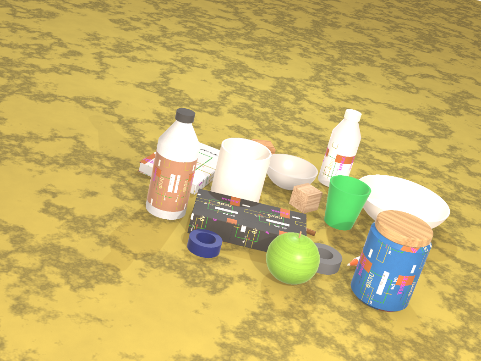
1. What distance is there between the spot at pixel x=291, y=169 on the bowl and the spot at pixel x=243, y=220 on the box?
roughly 297 mm
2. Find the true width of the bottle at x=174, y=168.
The bottle at x=174, y=168: about 66 mm.
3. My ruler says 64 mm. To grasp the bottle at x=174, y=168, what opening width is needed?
I'll go with the given 64 mm.
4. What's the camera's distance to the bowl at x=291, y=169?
Depth: 1409 mm.
